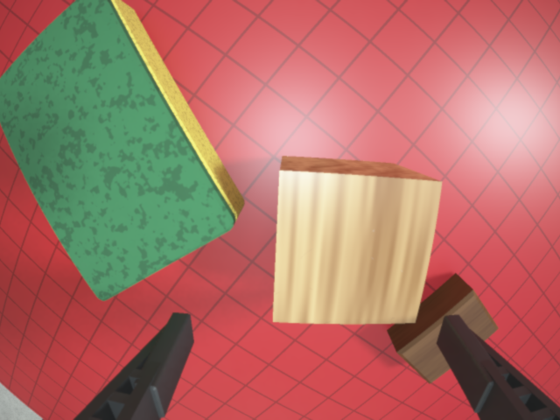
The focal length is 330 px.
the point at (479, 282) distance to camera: 5.2 inches
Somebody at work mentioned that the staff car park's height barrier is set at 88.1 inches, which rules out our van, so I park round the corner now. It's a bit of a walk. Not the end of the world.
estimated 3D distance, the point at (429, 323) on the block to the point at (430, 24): 4.7 inches
